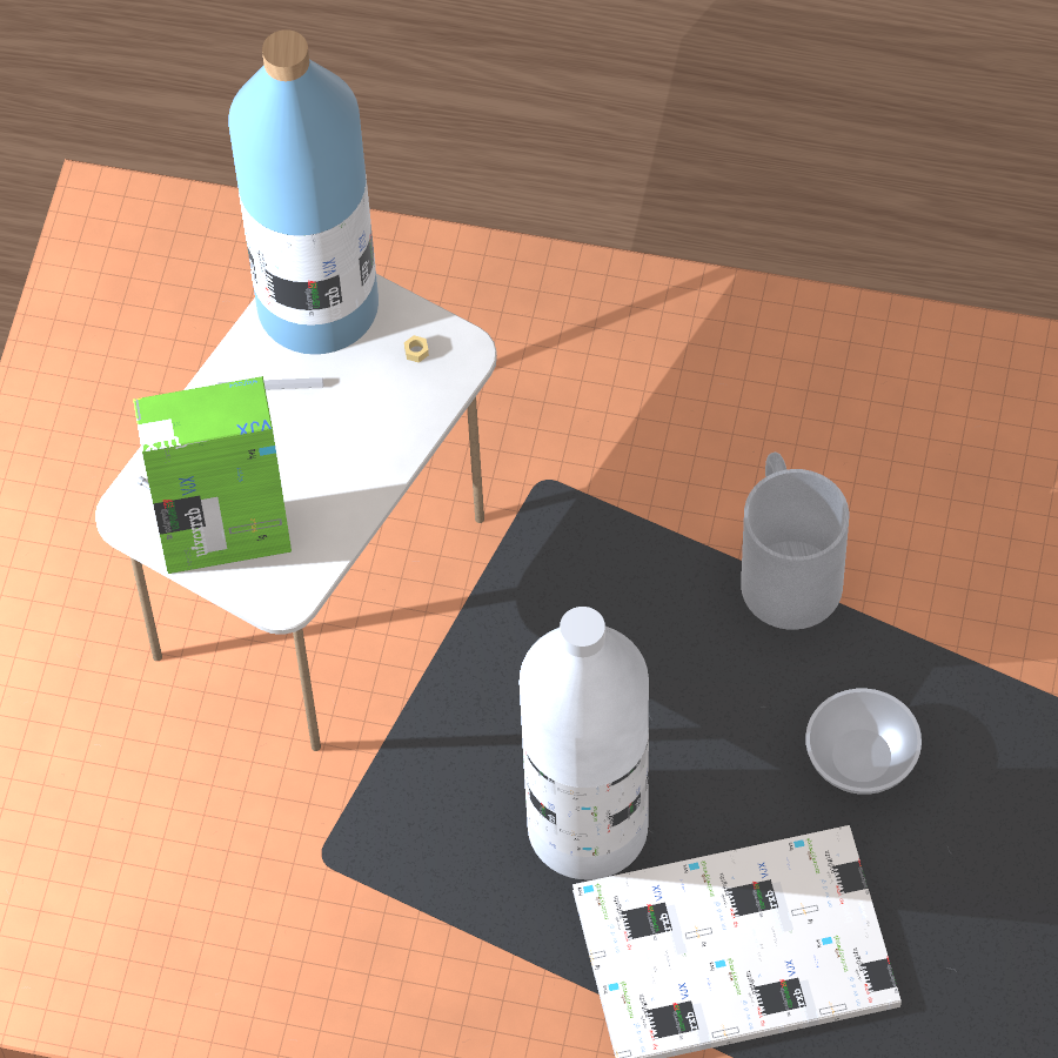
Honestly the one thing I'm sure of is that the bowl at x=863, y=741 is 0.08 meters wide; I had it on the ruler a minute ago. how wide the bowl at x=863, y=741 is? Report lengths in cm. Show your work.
Actual span ≈ 8.0 cm, as given
No estimate is needed, so the answer is 8.0 cm.
